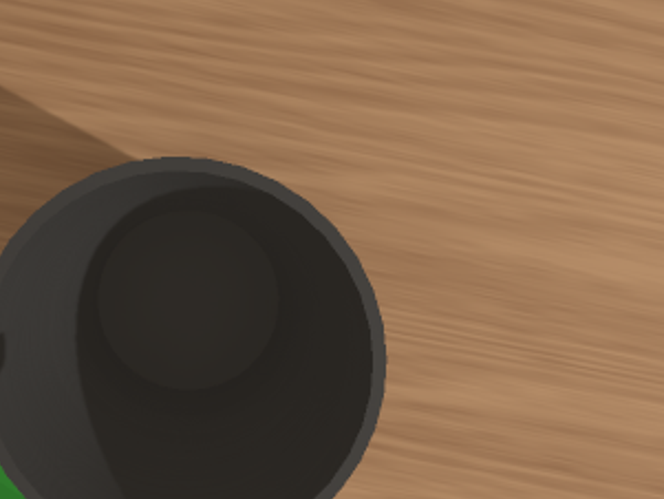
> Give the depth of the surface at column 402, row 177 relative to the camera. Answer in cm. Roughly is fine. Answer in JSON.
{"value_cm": 34}
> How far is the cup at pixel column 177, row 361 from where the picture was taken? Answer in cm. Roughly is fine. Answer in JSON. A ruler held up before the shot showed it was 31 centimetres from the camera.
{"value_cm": 31}
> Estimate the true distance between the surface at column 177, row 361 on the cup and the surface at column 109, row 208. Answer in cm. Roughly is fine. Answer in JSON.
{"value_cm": 8}
